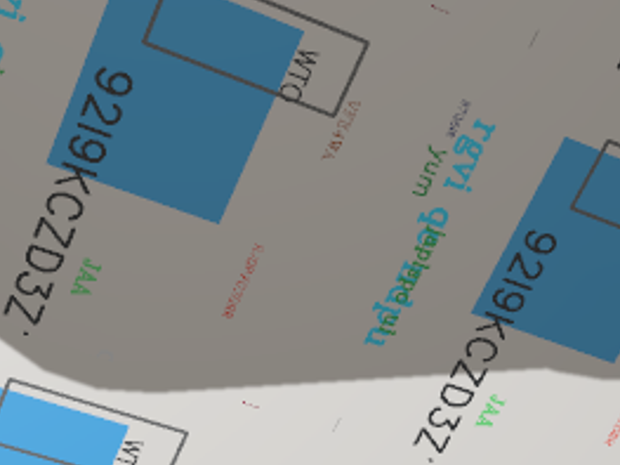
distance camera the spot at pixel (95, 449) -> 13.4 cm
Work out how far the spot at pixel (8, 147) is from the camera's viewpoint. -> 11.8 cm
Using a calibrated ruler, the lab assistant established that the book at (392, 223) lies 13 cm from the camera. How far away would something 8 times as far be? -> 104 cm
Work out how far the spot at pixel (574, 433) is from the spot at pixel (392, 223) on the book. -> 3.8 cm
